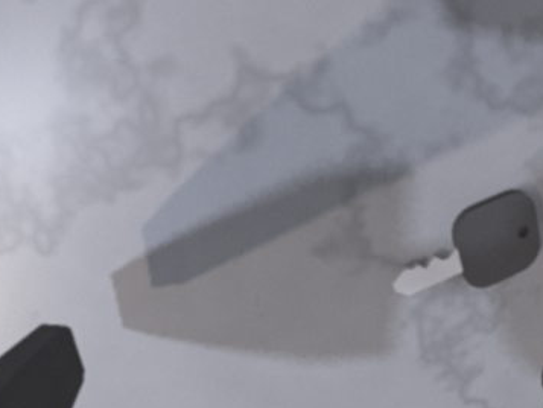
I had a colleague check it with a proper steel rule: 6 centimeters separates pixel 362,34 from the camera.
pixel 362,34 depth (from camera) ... 6 centimeters
